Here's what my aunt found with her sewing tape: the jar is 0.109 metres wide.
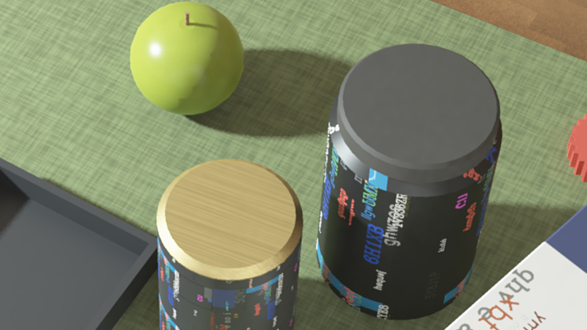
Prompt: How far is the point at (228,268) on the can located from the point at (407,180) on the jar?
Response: 0.126 metres

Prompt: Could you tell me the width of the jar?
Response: 0.109 metres

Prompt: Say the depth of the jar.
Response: 1.118 metres

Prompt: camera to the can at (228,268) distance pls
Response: 1.116 metres

